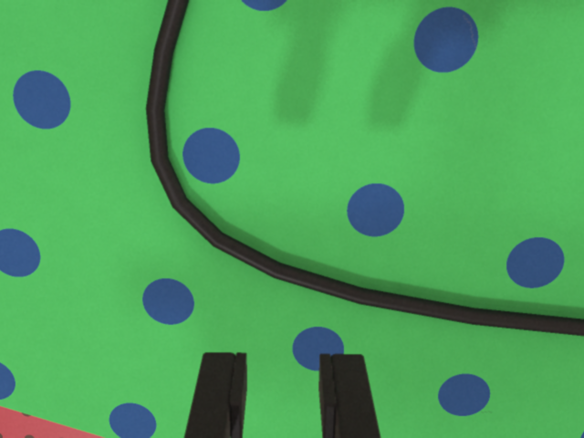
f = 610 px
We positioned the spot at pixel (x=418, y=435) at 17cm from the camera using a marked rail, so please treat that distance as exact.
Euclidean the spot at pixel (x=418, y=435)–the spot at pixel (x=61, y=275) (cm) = 11
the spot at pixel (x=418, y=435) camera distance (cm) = 17
